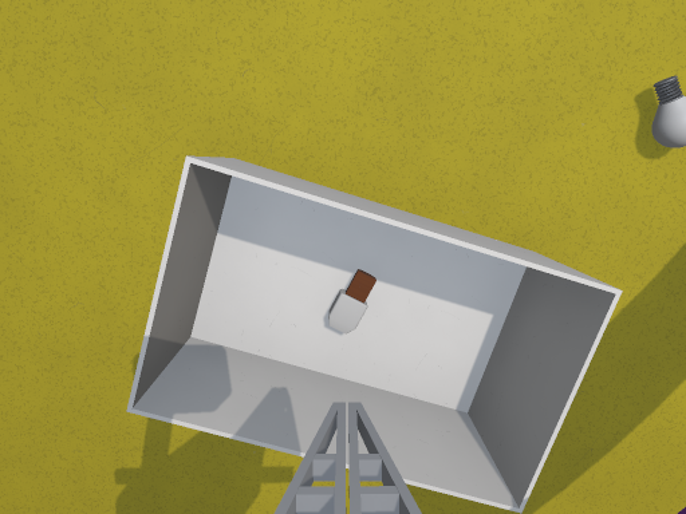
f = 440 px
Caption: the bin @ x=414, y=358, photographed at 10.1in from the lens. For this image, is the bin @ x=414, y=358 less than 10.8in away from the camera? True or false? True
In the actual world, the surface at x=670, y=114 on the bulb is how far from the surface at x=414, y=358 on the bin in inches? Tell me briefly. Straight line: 7.1in.
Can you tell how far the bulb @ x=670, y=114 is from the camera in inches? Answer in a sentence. It's 8.6in away.
